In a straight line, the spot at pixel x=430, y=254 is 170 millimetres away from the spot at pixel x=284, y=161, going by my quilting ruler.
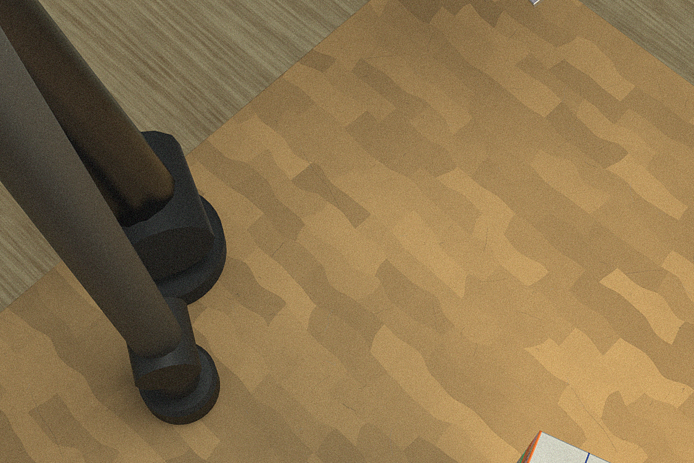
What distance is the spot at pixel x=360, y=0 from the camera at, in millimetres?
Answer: 1922 millimetres
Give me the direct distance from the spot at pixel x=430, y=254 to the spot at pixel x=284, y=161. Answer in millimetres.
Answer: 170 millimetres
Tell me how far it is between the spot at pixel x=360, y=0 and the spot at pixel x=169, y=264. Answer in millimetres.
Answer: 1129 millimetres
